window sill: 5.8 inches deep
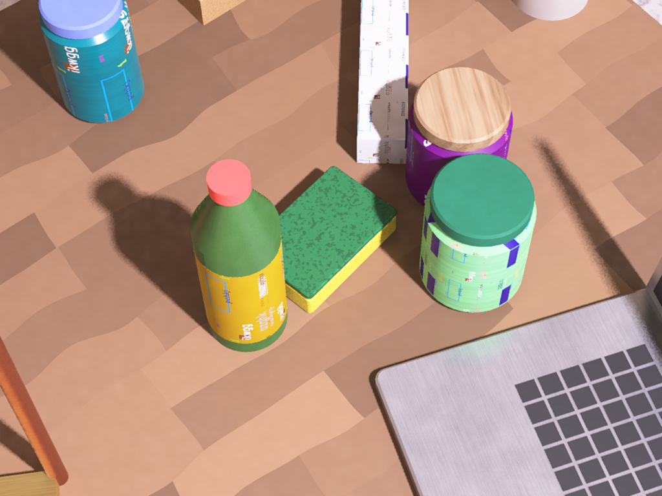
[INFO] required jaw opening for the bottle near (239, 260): 2.5 inches
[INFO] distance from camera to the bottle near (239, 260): 36 inches
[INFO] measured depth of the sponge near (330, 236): 41.5 inches
